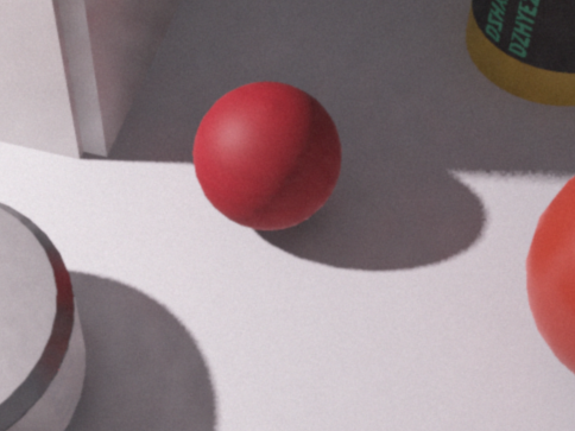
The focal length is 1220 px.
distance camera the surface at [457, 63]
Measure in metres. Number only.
0.406
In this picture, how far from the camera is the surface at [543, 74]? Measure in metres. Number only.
0.386
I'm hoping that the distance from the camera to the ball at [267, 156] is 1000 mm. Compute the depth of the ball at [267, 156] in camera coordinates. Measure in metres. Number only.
0.33
